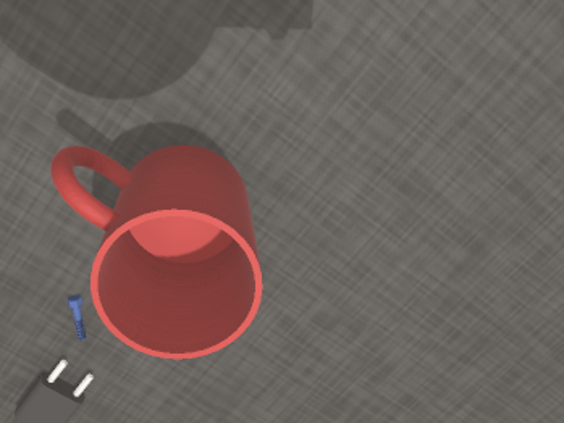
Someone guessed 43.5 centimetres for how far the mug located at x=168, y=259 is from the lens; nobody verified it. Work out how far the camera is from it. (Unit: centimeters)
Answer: 34.5 centimetres
